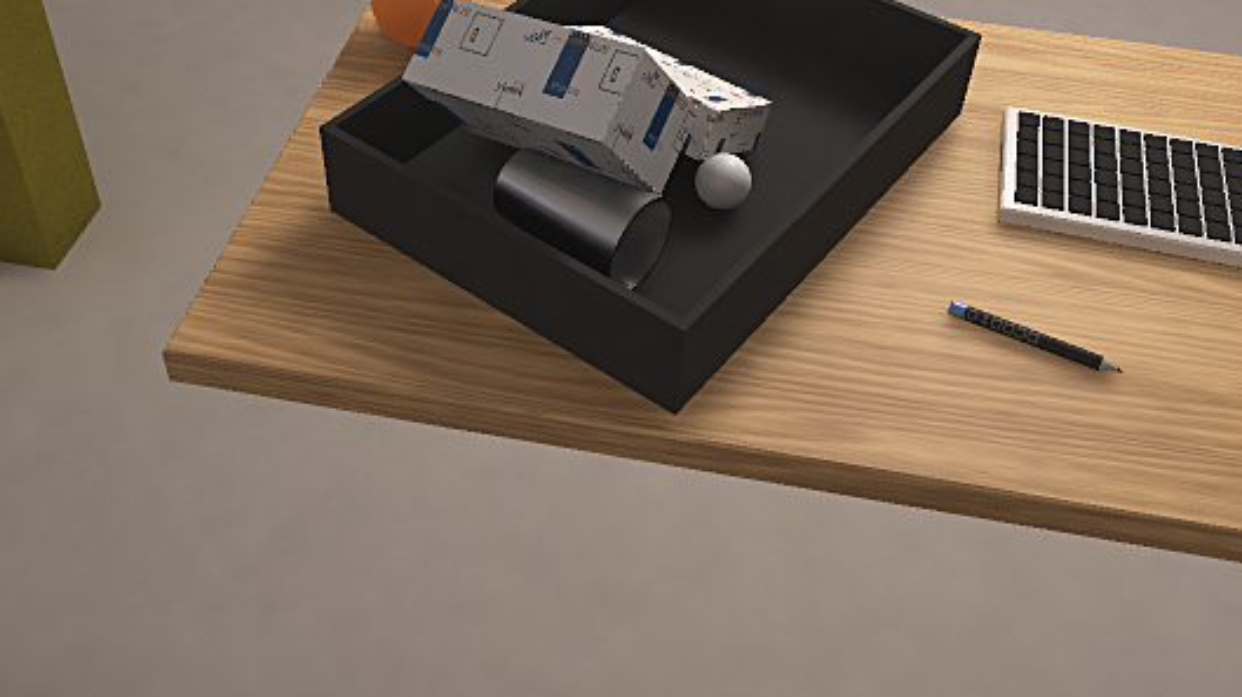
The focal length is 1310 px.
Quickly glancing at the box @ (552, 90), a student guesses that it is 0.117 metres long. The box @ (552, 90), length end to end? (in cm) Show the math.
Depth ≈ 86.7 cm
Edges: (419, 44), (686, 133)
Size in the image = √((686 - 419)² + (133 - 44)²) = 281 px
True size = depth · size in the image / focal length = 86.7 · 281 / 1310 = 18.6 cm
